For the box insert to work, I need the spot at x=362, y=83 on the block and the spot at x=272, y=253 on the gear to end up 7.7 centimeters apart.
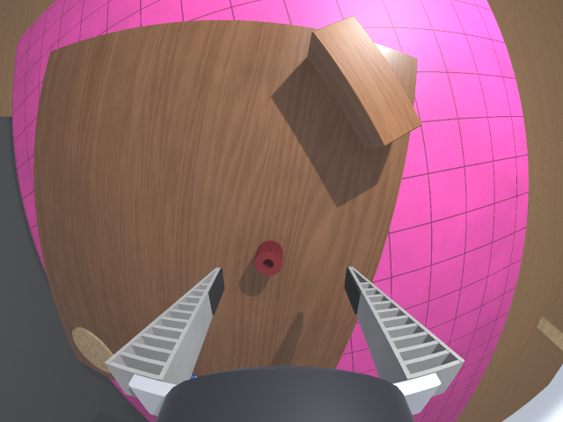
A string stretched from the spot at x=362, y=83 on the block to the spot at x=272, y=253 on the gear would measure 12.9 centimeters.
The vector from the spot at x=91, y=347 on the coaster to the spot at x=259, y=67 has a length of 42.7 centimeters.
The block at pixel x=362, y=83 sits 12.3 centimeters from the camera.
